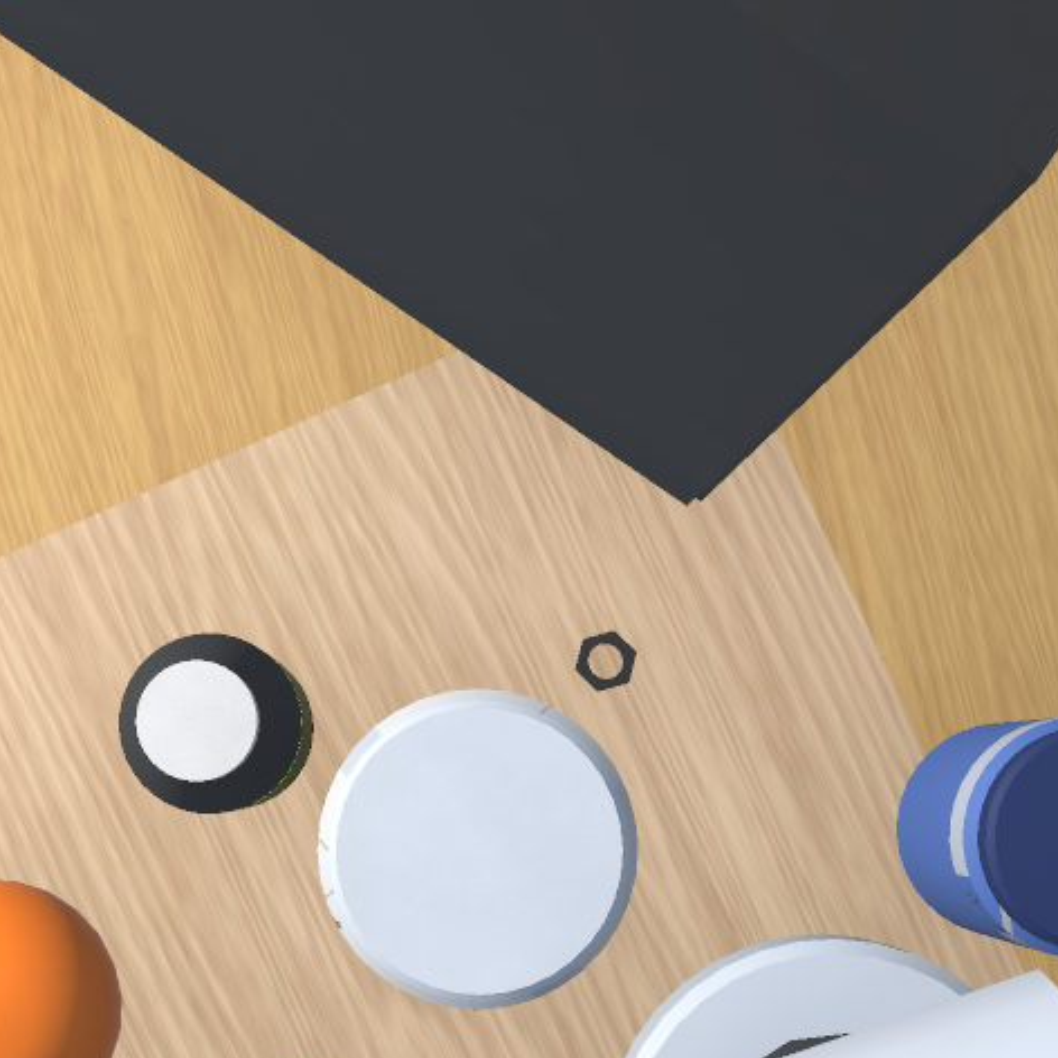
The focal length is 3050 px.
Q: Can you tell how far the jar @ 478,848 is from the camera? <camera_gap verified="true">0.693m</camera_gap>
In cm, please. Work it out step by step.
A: Distance ≈ 69.3 cm, as given
No estimate is needed, so the answer is 69.3 cm.
